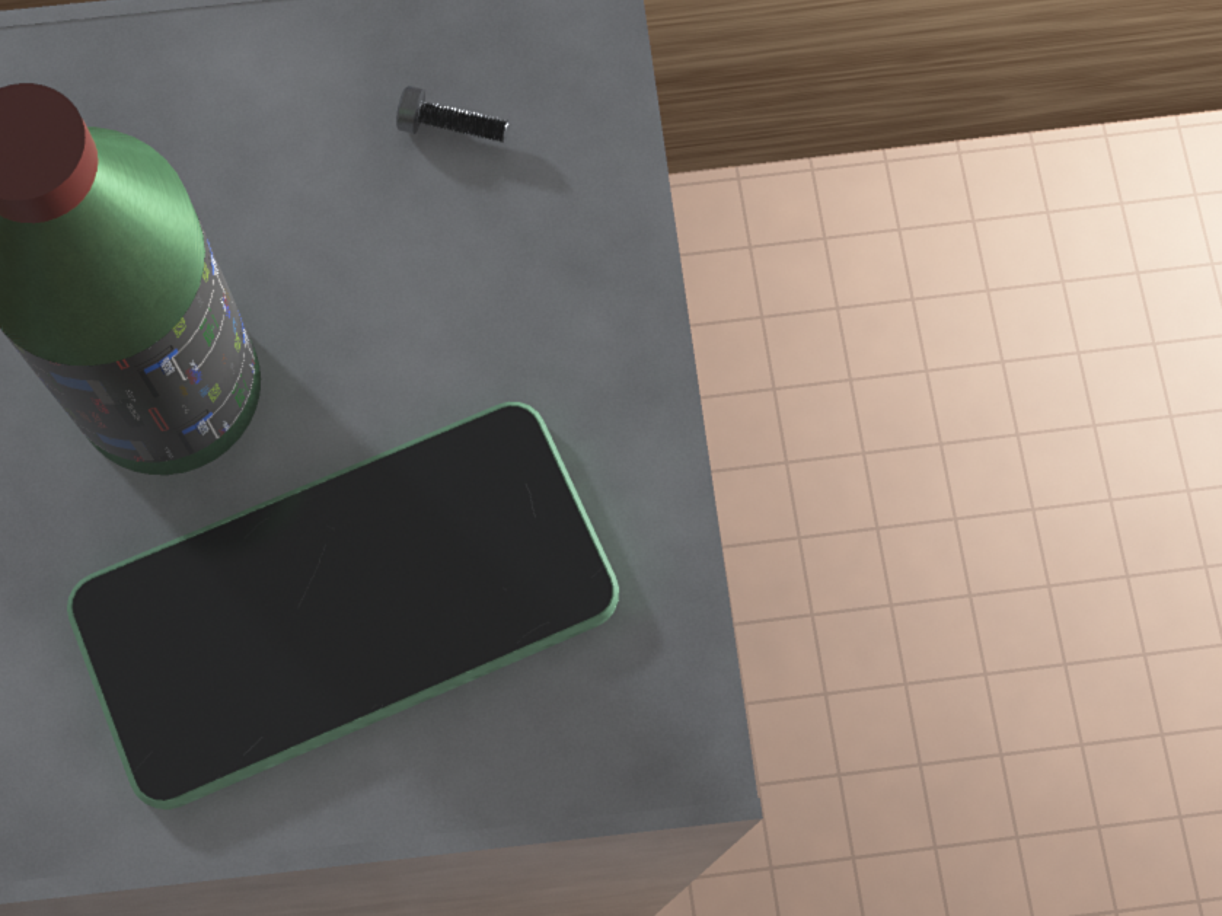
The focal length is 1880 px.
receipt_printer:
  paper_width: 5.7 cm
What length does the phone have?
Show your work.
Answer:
Distance from the camera ≈ 57.6 cm
Opposite edges: (101, 705), (578, 500)
Size in the image = √((578 − 101)² + (705 − 500)²) = 519 px
Physical size = distance from the camera × size in the image / focal length = 57.6 × 519 / 1880 = 15.9 cm
